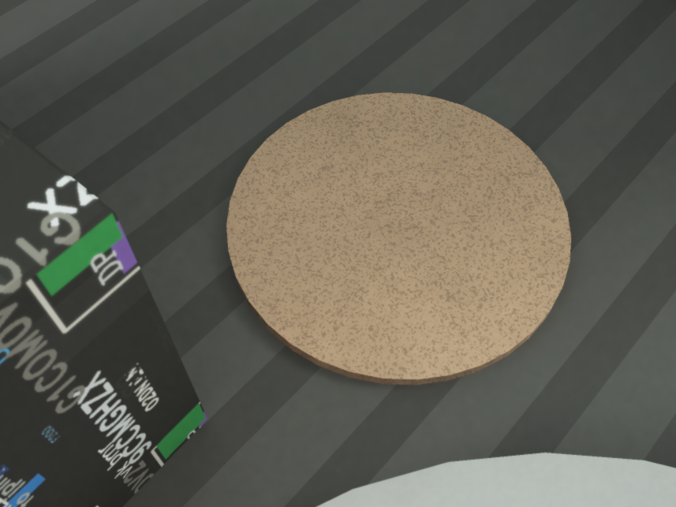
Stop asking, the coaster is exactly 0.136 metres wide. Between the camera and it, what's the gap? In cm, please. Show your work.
True span ≈ 13.6 cm (from the question)
Endpoints: (227, 233), (571, 244)
Span in pixels = √((571 − 227)² + (244 − 233)²) = 344 px
Focal length ≈ 730 px
Depth = focal length × true span / span in pixels = 730 × 13.6 / 344 = 28.9 cm
